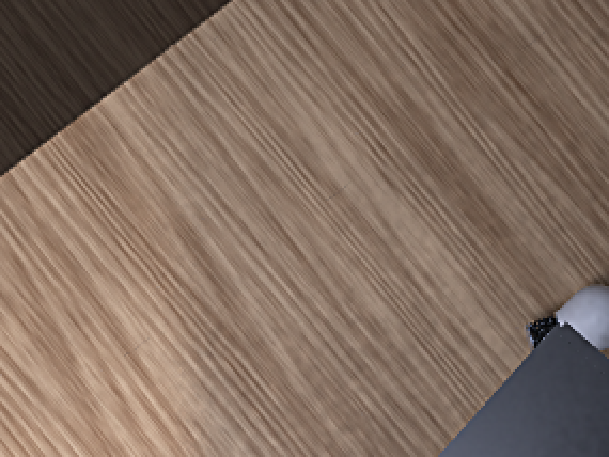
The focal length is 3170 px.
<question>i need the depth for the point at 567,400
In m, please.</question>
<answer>1.98 meters.</answer>
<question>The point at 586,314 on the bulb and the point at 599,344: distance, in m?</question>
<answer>0.03 meters.</answer>
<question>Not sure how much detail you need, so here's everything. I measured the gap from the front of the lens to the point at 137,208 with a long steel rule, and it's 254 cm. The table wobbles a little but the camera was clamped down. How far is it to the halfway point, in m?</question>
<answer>1.27 meters.</answer>
